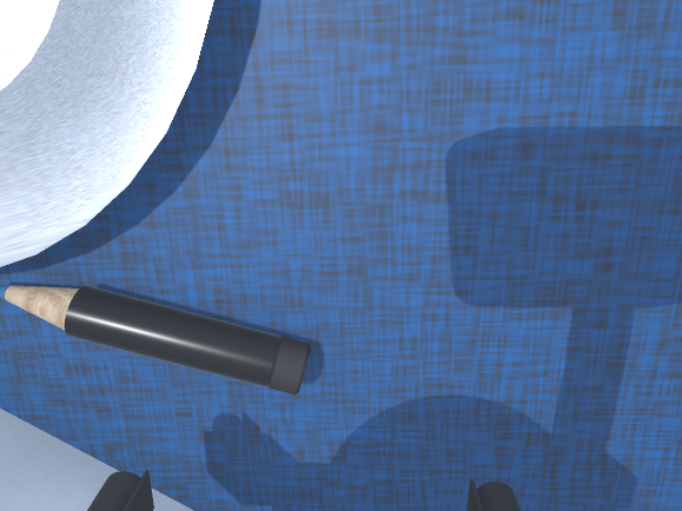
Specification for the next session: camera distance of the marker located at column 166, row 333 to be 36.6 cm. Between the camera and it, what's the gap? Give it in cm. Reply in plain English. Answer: It's 14.8 cm away.
